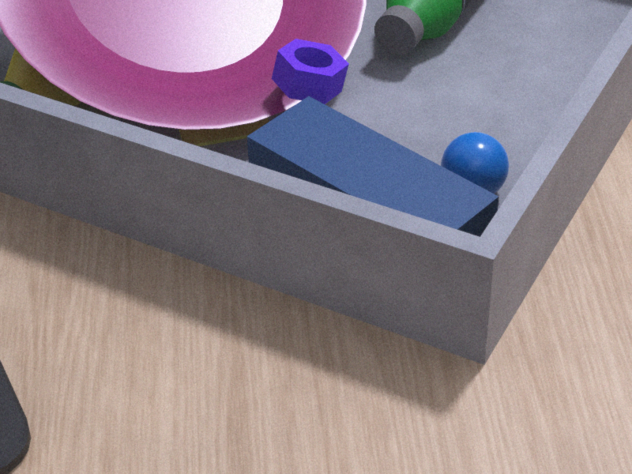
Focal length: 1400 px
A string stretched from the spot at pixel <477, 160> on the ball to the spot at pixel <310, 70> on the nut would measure 0.117 m.
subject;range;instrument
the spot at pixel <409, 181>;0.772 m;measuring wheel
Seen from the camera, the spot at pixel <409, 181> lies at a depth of 0.772 m.
